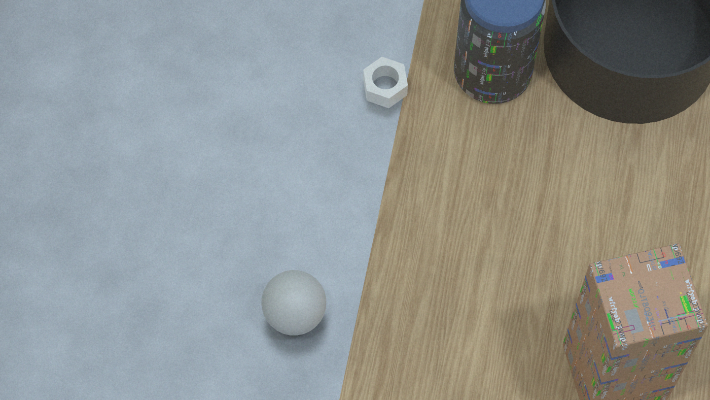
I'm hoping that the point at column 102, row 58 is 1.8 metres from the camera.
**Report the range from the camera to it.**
1.6 metres

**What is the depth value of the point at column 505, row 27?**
1.5 metres

